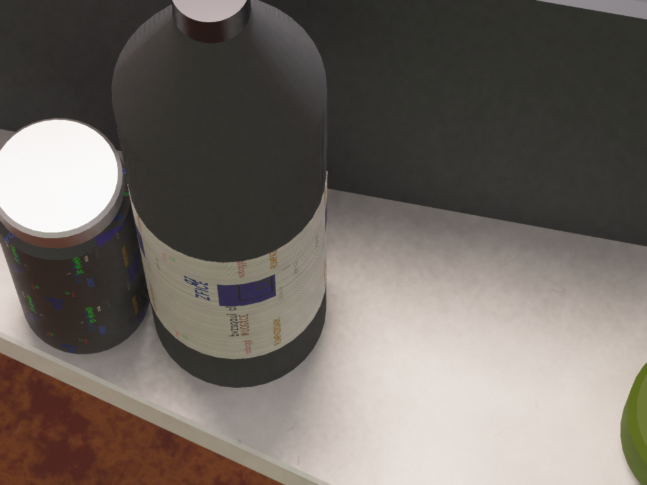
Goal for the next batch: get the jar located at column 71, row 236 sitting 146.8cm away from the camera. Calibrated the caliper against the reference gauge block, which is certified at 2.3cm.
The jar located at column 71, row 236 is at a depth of 94.9cm.
